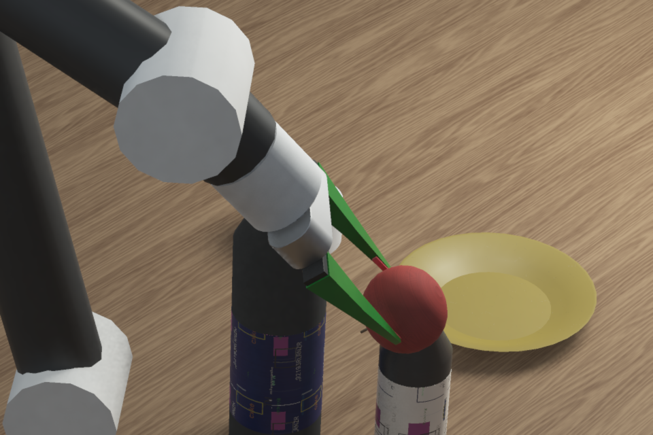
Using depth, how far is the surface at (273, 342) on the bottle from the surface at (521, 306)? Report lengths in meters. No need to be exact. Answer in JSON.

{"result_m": 0.4}

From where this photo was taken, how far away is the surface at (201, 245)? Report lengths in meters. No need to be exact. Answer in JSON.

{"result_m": 2.8}

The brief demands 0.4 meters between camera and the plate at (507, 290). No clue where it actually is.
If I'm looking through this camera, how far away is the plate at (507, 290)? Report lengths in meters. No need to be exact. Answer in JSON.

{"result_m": 2.8}

